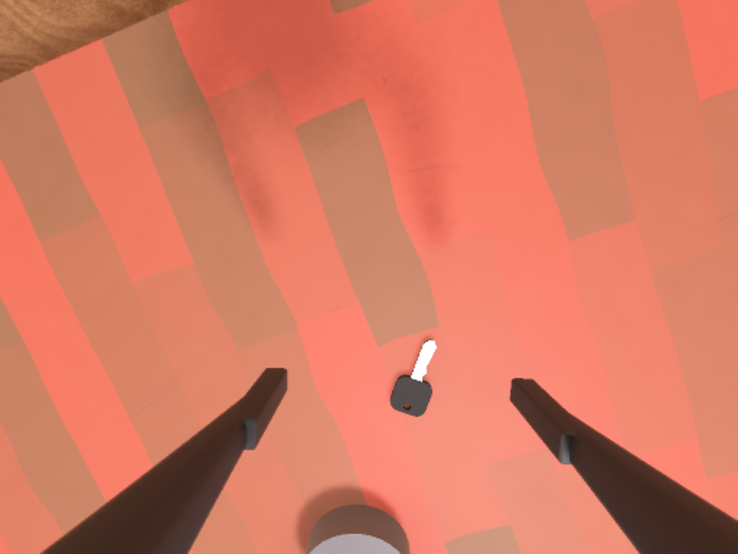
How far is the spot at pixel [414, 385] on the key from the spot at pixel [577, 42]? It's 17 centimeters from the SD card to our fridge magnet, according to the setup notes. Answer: 18.2 centimeters.
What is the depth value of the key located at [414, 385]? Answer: 18.3 centimeters.
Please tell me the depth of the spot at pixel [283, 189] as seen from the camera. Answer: 17.3 centimeters.
